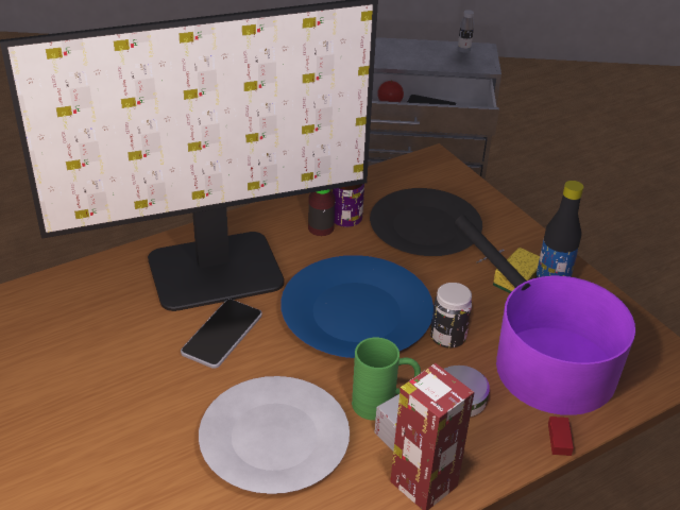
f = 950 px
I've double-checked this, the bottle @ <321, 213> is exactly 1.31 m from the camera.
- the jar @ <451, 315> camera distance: 1.13 m
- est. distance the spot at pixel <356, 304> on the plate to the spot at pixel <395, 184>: 0.28 m
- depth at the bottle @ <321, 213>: 1.31 m
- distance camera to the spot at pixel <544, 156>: 2.65 m
